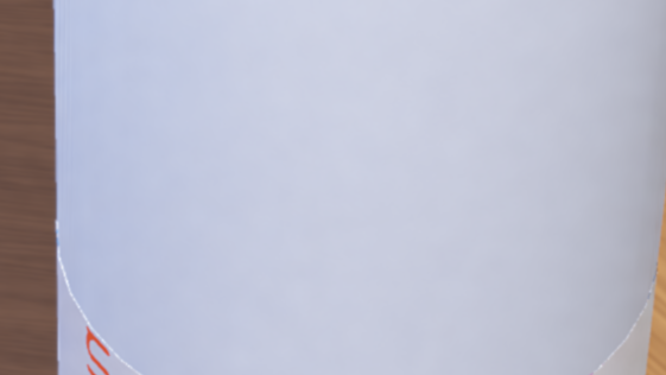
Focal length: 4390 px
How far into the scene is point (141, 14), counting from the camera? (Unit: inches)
23
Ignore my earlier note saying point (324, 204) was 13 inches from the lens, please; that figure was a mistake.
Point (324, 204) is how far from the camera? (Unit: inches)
23
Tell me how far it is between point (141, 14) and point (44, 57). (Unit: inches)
65
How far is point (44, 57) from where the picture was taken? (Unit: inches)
87
